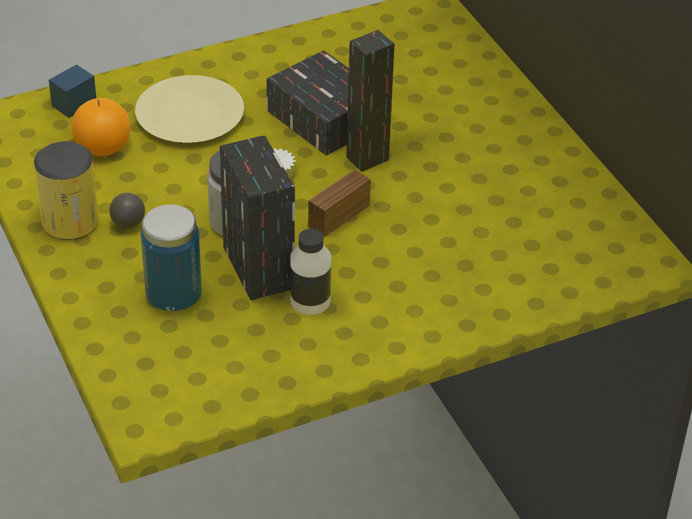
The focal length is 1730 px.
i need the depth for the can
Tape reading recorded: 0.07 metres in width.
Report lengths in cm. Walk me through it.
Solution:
Real size = 7.0 cm (your figure)
Endpoints: (37, 193), (95, 187)
Apparent size = √((95 - 37)² + (193 - 187)²) = 58 px
Depth = focal length · real size / apparent size = 1730 · 7.0 / 58 = 208.8 cm
